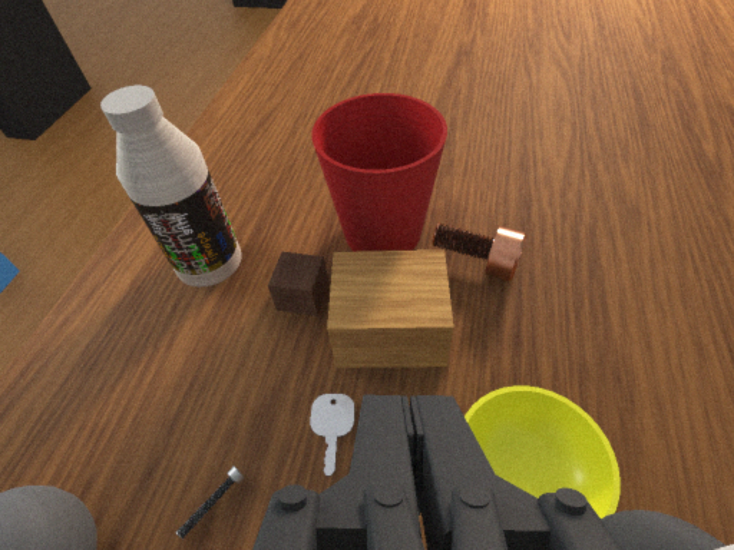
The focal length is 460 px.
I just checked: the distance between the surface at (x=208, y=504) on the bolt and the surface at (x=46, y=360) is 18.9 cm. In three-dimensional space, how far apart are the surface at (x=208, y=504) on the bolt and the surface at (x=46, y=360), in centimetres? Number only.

18.9

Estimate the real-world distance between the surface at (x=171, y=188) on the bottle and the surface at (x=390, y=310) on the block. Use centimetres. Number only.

17.3

